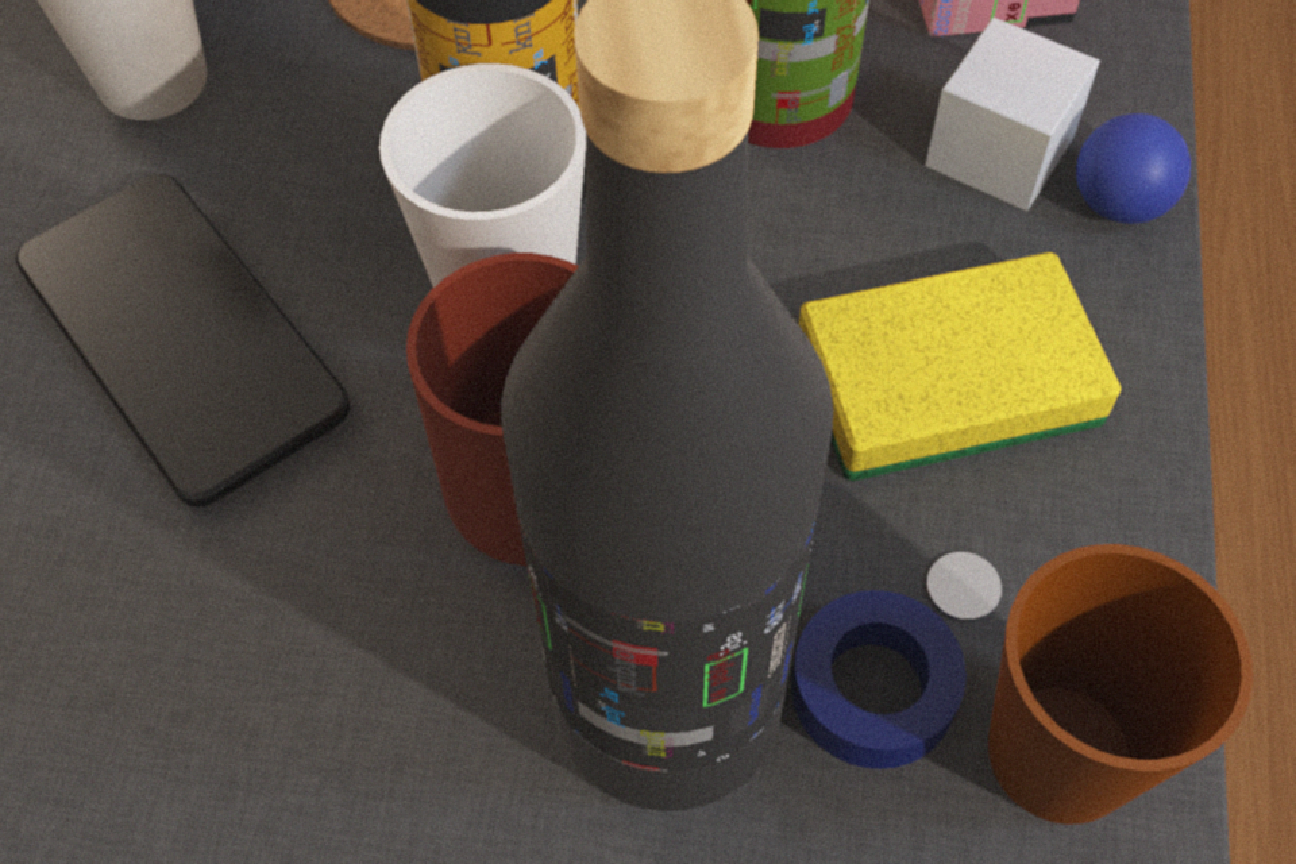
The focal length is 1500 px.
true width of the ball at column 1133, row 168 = 4.1 cm.
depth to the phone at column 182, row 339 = 57.2 cm.
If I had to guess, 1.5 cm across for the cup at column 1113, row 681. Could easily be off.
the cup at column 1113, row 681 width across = 8.6 cm.
